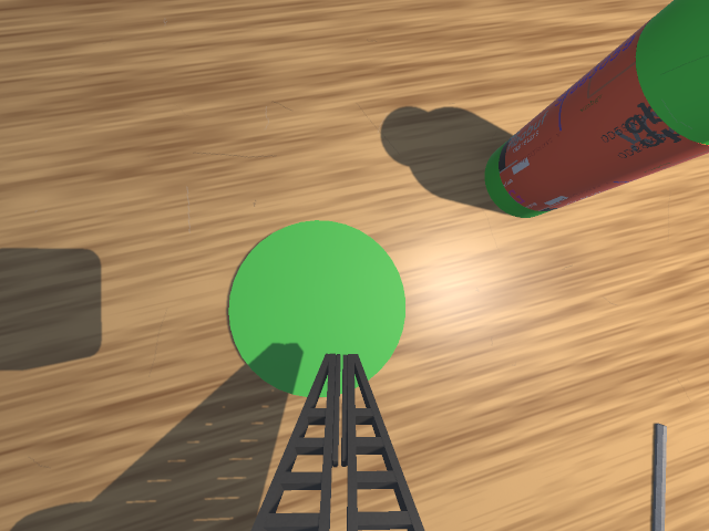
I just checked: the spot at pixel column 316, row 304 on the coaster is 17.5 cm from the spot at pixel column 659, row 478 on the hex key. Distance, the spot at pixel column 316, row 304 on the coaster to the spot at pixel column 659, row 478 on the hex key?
17.5 cm

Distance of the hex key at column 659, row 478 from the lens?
12.4 cm

